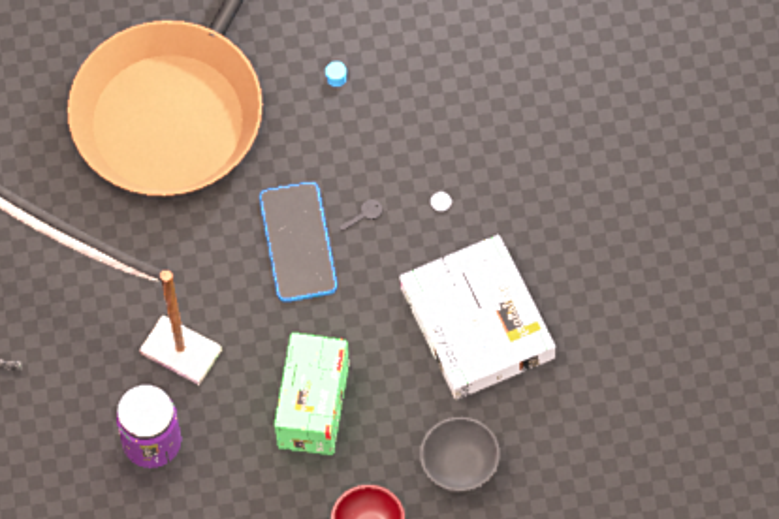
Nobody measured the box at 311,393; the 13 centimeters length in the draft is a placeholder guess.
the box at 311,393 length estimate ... 14 centimeters
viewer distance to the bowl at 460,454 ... 553 centimeters
